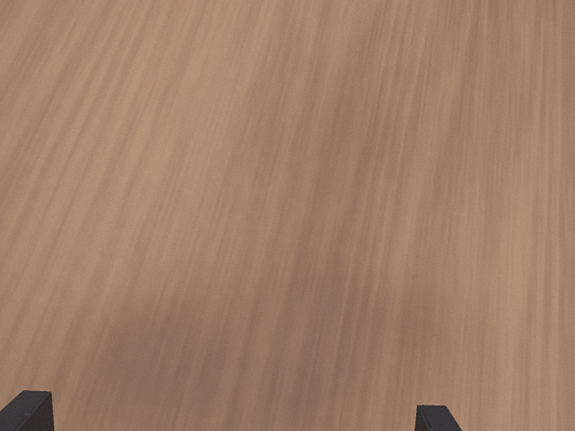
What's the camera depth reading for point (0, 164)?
Point (0, 164) is at a depth of 219 mm.
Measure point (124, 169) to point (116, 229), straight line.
The Euclidean distance from point (124, 169) to point (116, 229) measures 30 mm.
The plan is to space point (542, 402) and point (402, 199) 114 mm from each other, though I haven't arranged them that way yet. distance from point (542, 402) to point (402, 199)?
As the crow flies, point (542, 402) to point (402, 199) is 120 mm.
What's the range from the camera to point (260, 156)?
Point (260, 156) sits 250 mm from the camera.
